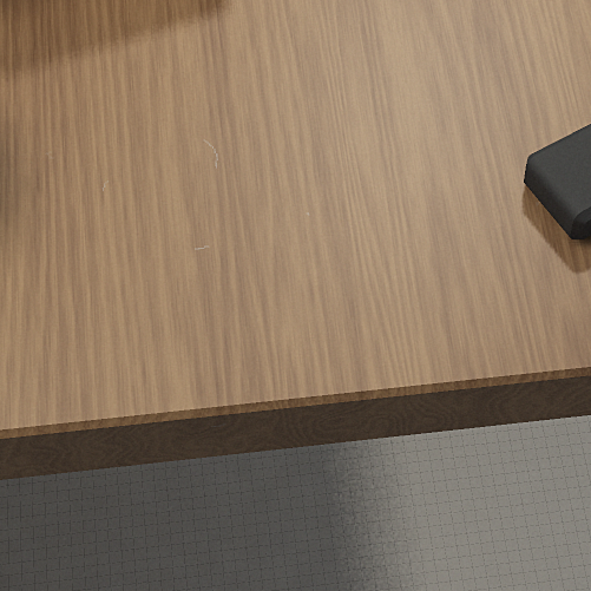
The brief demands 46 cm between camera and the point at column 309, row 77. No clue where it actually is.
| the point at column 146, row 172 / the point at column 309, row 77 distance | 7 cm. |
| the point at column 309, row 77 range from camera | 62 cm. |
